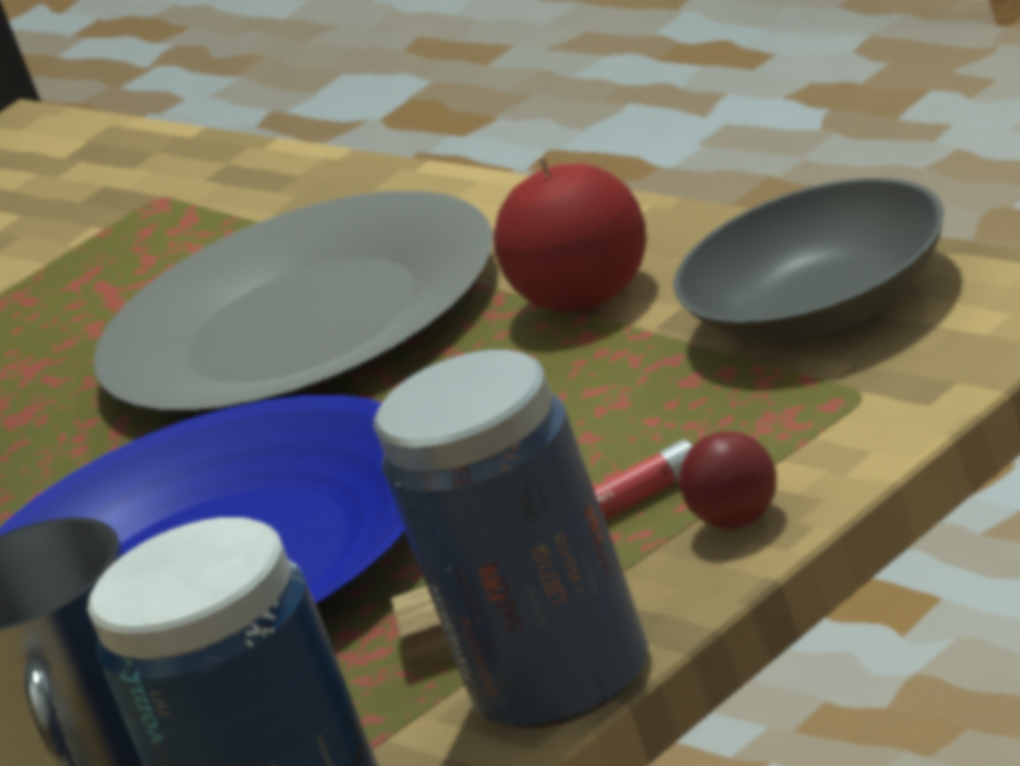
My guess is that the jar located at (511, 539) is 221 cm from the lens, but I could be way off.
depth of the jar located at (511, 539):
179 cm
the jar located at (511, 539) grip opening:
7 cm
